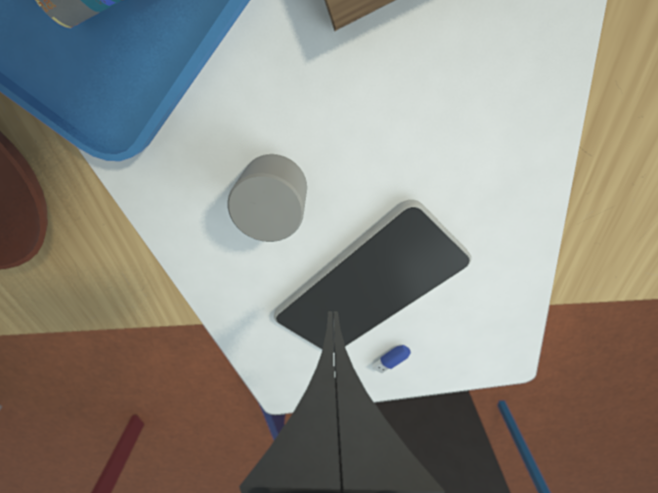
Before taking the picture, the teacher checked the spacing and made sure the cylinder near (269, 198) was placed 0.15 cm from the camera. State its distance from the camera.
Roughly 0.15 meters. The 0.15 cm figure must have the wrong number or unit.
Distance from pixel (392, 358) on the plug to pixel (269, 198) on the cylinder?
0.19 meters
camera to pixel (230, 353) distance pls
0.28 meters
